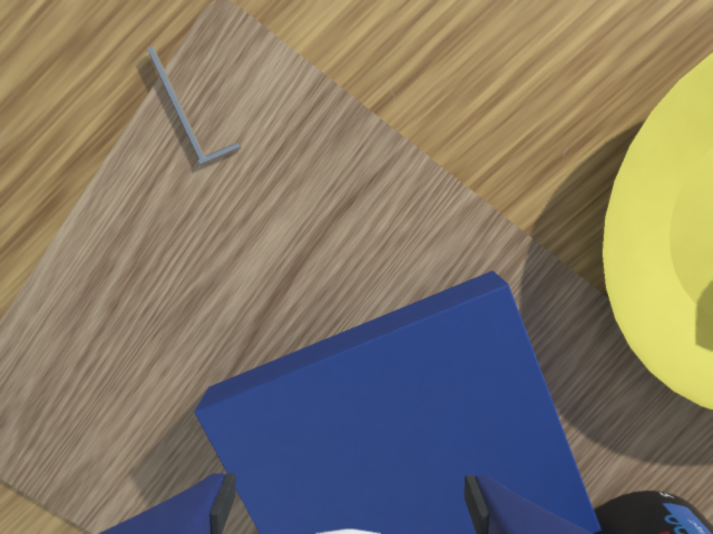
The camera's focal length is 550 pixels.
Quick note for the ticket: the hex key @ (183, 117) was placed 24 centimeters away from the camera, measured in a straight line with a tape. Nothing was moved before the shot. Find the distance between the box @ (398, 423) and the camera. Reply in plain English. The camera sees the box @ (398, 423) at a depth of 24.6 centimeters.
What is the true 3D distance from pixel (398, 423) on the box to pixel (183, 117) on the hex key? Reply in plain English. From pixel (398, 423) on the box to pixel (183, 117) on the hex key it is 16.5 centimeters.
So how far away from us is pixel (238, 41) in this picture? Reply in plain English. The depth at pixel (238, 41) is 23.6 centimeters.
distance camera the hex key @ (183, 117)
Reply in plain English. The depth of the hex key @ (183, 117) is 24 centimeters.
